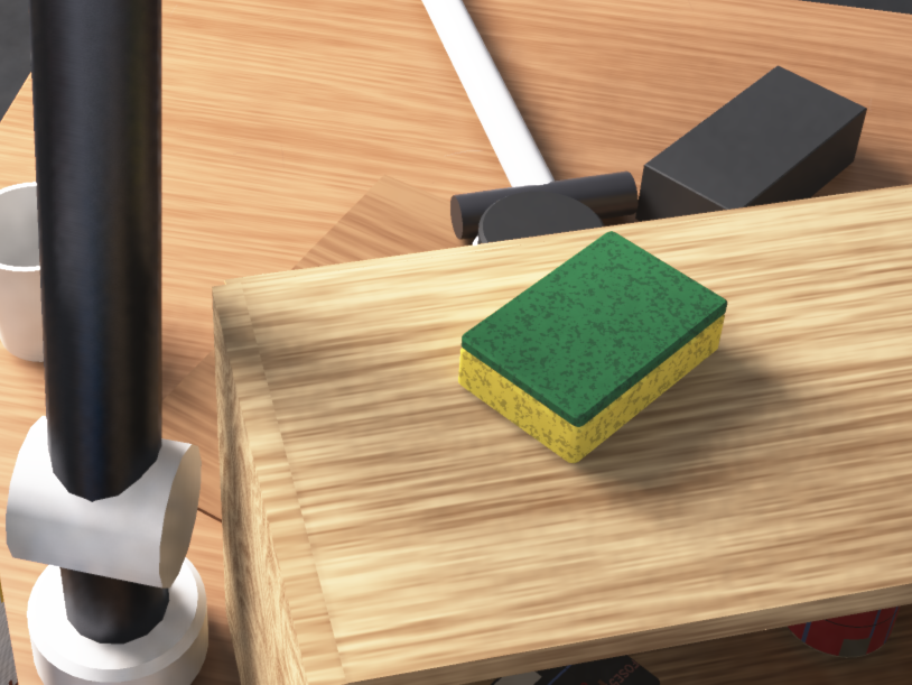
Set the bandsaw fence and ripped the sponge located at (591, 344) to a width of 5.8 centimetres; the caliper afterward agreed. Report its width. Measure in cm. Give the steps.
Real size ≈ 5.8 cm (your figure)
So the width is 5.8 cm.
